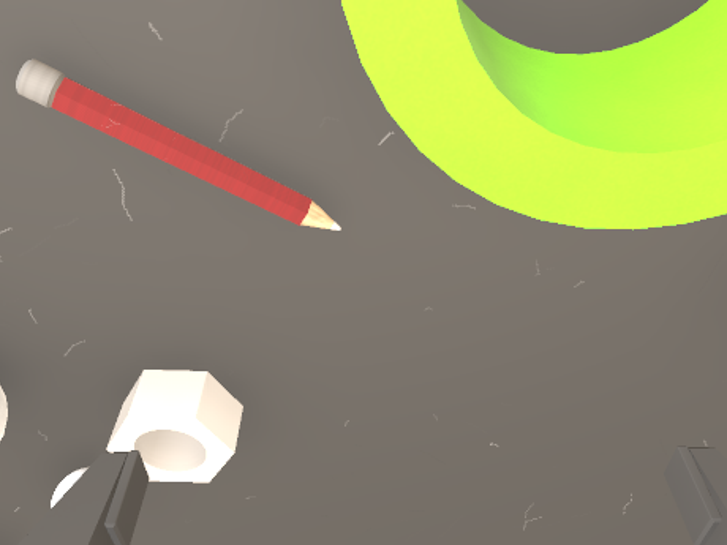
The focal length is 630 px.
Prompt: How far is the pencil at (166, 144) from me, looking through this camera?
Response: Approximately 15.5 cm.

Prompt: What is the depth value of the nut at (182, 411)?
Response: Approximately 20.8 cm.

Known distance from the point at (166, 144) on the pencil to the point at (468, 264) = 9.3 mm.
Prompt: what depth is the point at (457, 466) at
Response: Estimated at 26 cm.

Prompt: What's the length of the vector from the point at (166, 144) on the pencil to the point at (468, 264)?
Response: I think there's been a mix-up: it looks like 9.3 cm, not 9.3 mm.

